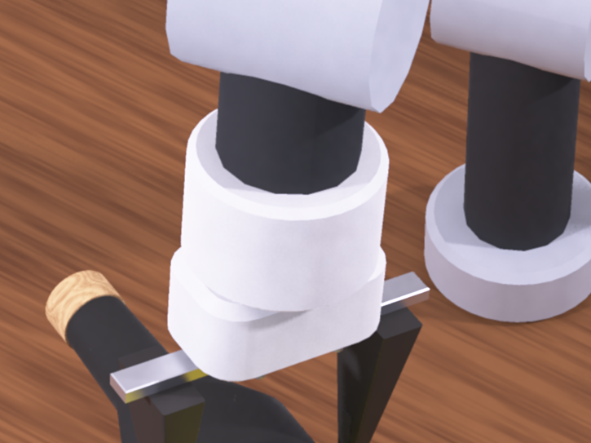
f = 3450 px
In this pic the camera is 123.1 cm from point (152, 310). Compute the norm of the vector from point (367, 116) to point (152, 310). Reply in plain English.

I get 12.6 cm.

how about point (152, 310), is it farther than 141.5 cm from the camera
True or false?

false

